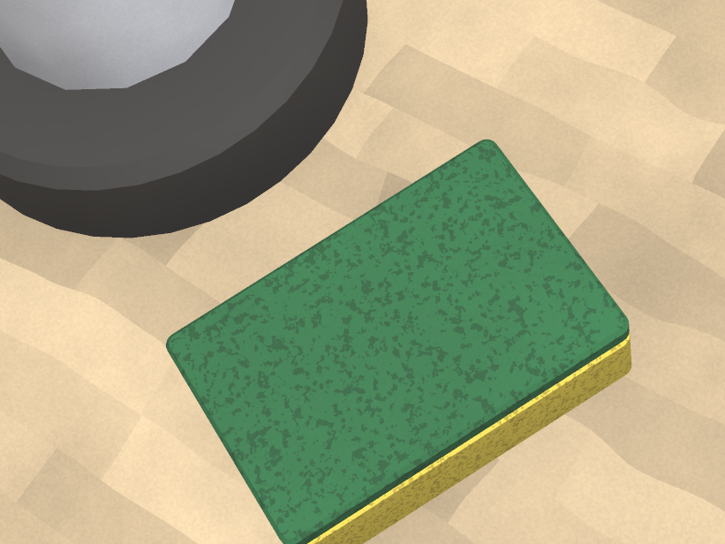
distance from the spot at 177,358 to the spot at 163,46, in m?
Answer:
0.072 metres.
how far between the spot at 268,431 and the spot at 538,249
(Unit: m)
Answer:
0.07 metres.
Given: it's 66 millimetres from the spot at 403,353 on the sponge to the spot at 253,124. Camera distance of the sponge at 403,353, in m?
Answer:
0.355 metres.
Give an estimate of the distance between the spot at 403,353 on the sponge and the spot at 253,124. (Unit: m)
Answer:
0.066 metres.
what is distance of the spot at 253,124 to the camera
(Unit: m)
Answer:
0.38 metres.
